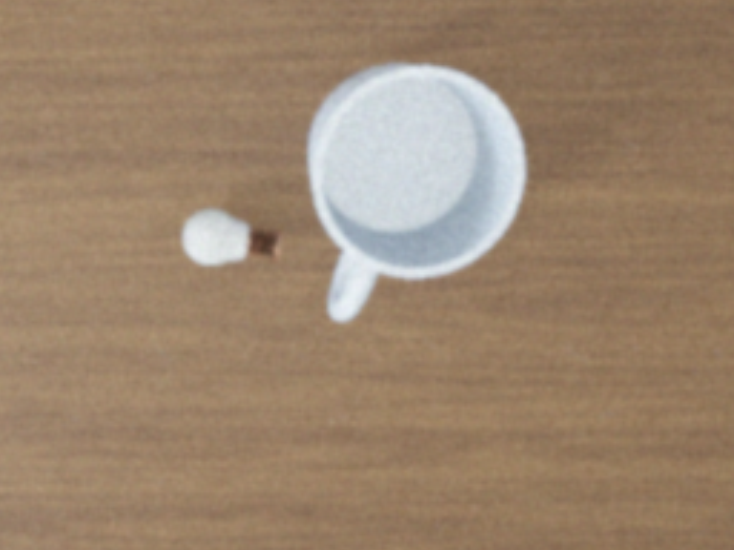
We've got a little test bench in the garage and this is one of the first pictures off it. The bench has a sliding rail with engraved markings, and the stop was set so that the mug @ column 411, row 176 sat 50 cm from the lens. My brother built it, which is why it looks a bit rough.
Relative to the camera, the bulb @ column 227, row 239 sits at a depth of 47.4 cm.
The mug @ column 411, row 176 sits 50 cm from the camera.
